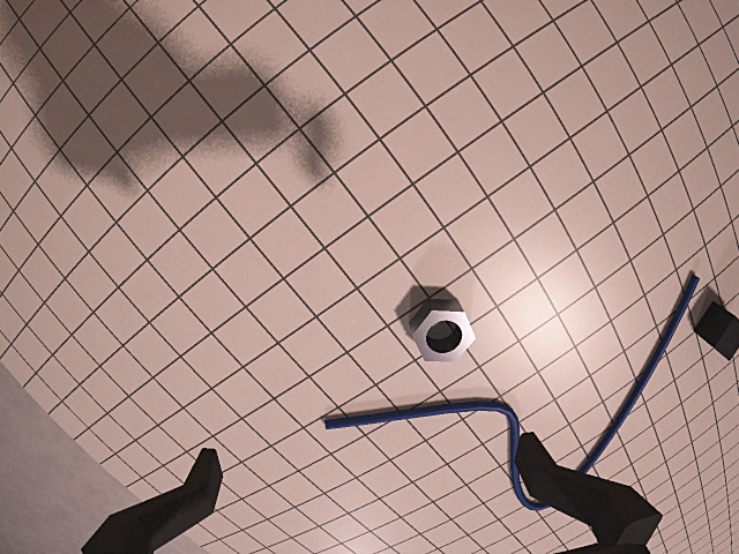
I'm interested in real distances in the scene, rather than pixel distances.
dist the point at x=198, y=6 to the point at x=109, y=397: 266mm.
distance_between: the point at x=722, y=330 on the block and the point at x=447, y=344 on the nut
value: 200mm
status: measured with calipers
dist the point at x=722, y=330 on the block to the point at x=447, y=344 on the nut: 200mm.
